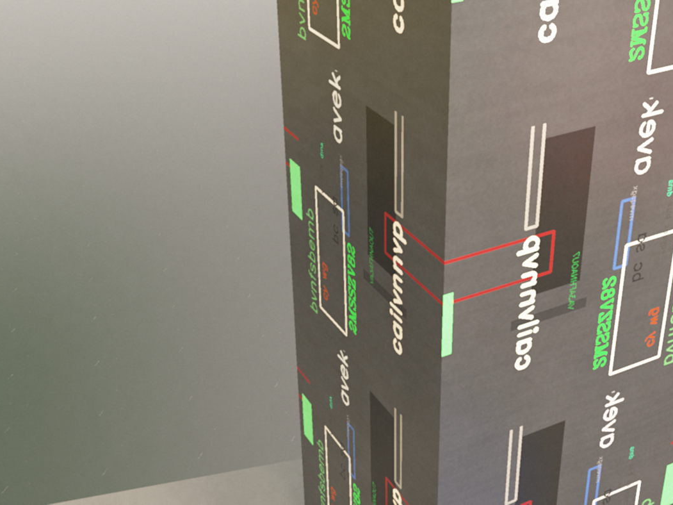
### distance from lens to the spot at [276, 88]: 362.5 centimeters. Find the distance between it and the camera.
362.5 centimeters

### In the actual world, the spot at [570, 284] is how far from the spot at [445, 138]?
5.4 centimeters

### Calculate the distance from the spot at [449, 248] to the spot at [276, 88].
346.3 centimeters

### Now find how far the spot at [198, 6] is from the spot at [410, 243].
439.9 centimeters

